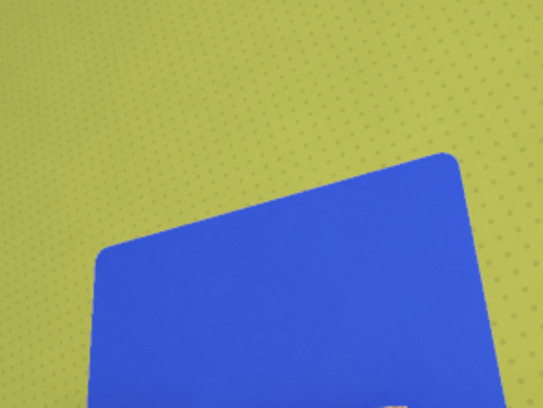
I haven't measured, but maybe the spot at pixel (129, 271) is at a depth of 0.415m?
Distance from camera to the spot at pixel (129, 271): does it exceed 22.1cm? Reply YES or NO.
YES.

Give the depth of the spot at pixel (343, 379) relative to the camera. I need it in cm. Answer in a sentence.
The camera is 23.6cm from the spot at pixel (343, 379).

